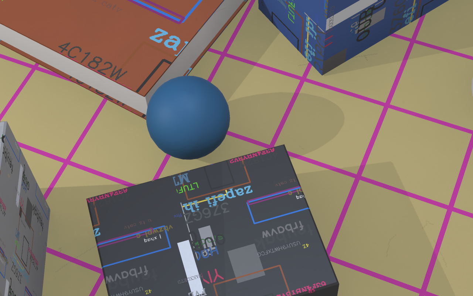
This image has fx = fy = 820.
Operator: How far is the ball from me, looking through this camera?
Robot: The ball has a depth from the camera of 372 millimetres.
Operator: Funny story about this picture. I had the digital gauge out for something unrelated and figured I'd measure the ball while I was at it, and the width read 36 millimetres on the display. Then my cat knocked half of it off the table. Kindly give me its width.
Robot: The ball has a width of 36 millimetres.
